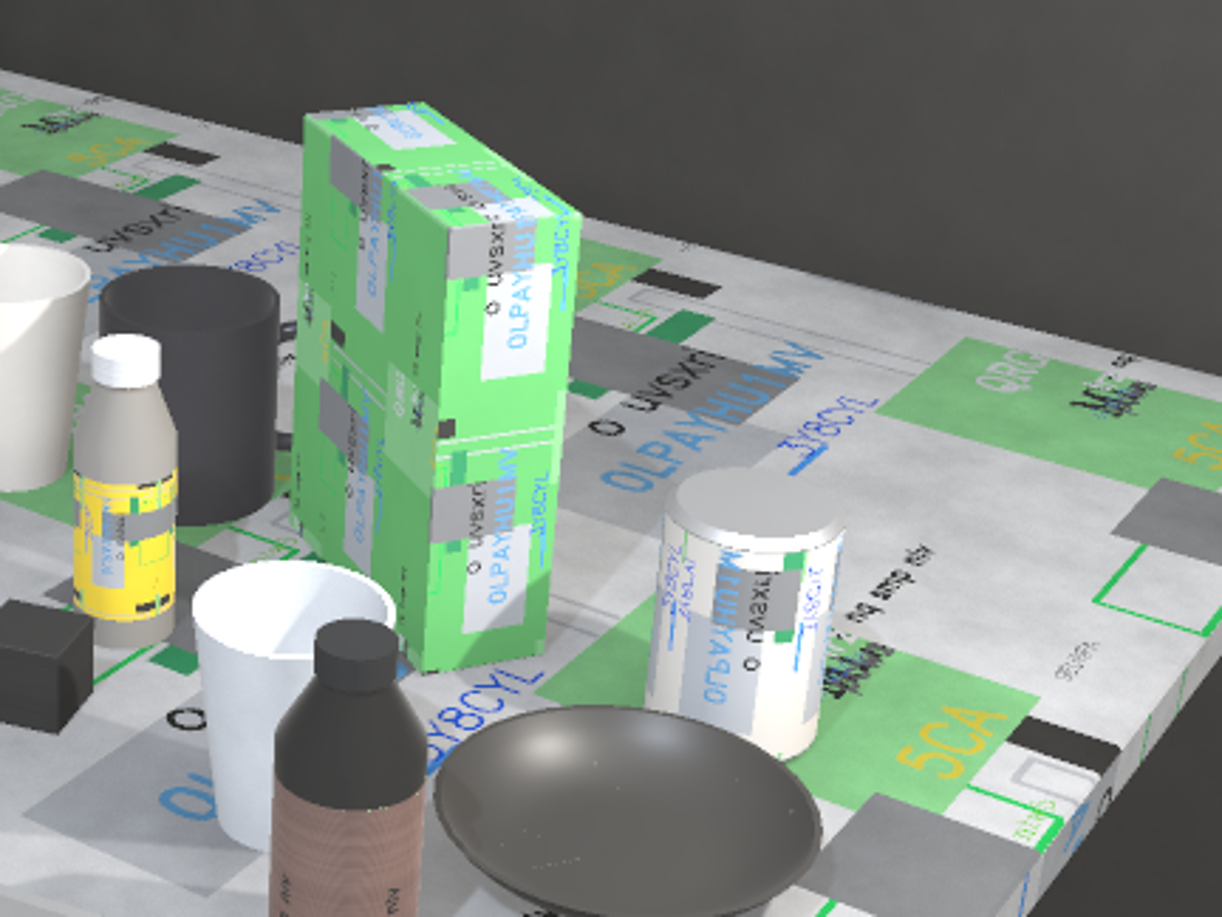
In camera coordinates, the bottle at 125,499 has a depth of 1141 millimetres.
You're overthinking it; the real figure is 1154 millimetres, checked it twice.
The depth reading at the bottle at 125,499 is 1154 millimetres.
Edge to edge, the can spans 71 millimetres.
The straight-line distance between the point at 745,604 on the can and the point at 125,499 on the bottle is 276 millimetres.
